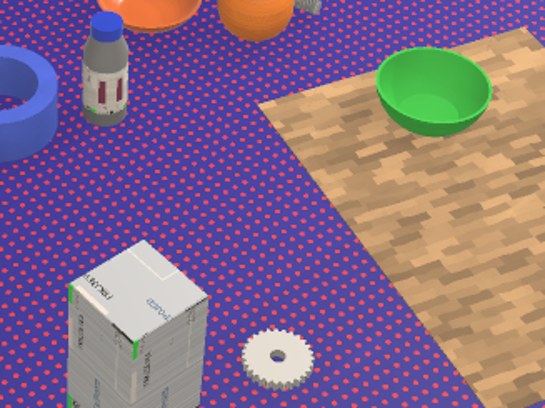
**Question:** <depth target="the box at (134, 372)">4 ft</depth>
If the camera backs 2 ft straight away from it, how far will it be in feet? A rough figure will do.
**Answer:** 6

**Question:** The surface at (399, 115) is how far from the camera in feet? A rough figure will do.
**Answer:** 5

